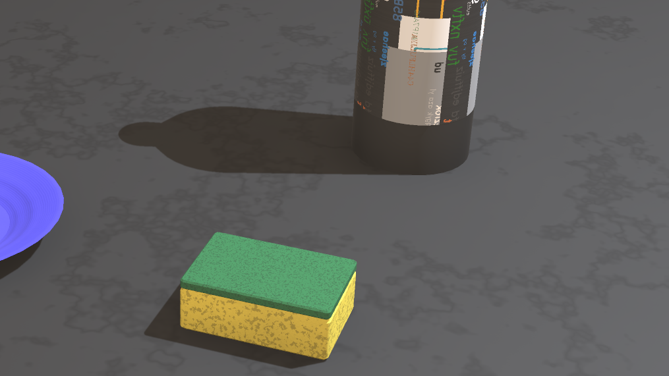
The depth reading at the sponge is 73.1 centimetres.
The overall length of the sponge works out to 10.1 centimetres.
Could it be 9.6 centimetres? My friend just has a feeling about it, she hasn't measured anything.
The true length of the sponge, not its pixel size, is 10.1 centimetres.
